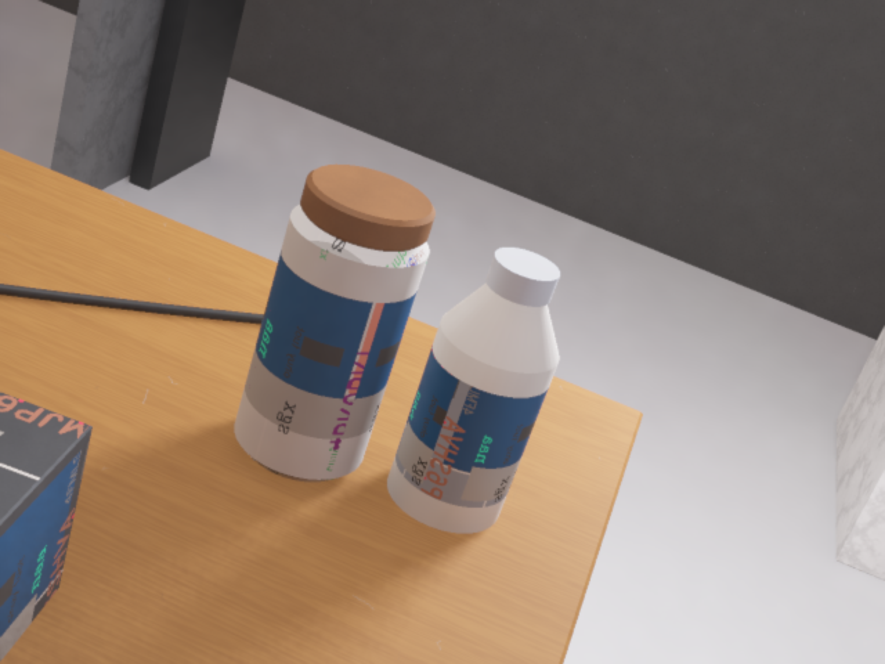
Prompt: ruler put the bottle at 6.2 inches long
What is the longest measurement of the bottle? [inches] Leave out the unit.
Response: 6.2

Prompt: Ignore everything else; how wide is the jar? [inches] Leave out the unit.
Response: 2.8

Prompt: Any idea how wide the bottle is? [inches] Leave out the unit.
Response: 2.5

